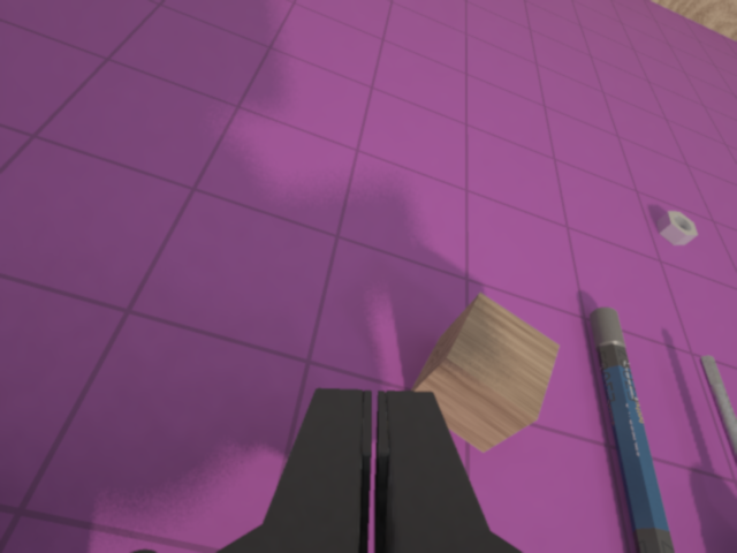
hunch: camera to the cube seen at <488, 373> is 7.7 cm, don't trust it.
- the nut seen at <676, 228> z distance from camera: 20.2 cm.
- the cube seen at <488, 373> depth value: 10.6 cm.
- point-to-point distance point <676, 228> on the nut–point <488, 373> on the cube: 14.5 cm.
